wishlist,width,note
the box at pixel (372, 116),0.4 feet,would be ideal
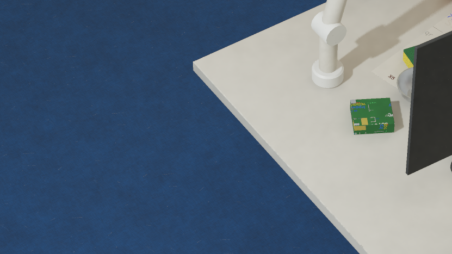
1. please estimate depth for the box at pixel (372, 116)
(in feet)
11.3
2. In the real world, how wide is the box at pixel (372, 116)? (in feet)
0.3
